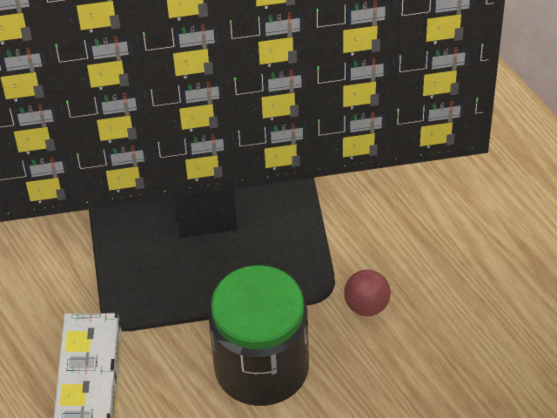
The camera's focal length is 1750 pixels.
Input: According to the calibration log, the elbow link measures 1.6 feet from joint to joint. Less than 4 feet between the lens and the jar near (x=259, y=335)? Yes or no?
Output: no
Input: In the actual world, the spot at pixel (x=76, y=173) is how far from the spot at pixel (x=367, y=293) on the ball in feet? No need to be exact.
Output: Roughly 1 foot.
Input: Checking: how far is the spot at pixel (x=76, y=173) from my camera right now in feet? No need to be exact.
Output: The spot at pixel (x=76, y=173) sits about 5 feet away.
